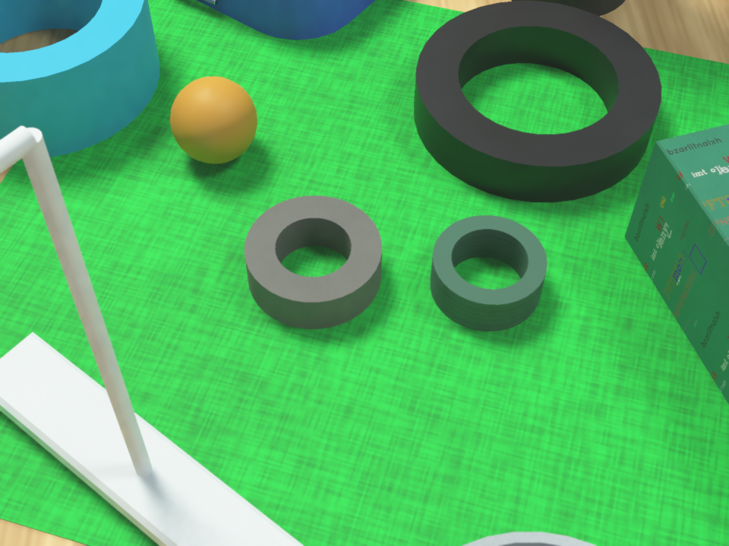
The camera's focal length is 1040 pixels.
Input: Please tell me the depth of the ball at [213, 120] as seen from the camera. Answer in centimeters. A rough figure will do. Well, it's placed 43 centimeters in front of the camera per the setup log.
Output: 43 centimeters
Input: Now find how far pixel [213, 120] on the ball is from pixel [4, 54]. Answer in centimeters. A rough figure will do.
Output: 9 centimeters
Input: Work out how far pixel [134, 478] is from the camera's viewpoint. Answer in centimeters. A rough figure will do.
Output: 35 centimeters
